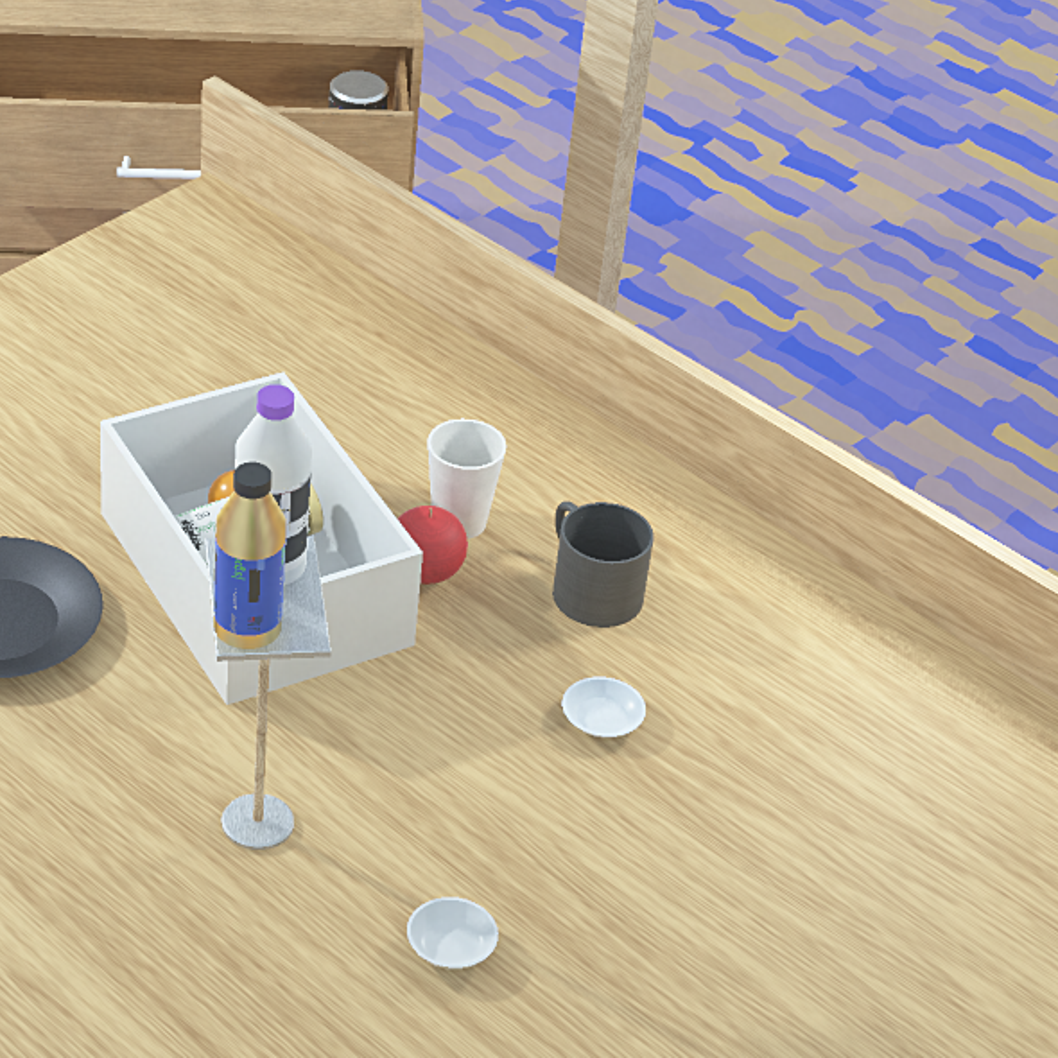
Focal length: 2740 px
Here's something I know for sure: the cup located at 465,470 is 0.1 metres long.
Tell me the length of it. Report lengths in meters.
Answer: 0.1
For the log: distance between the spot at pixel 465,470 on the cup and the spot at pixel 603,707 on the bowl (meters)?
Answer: 0.29
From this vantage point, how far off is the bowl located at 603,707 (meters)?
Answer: 2.68
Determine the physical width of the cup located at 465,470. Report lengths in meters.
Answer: 0.07
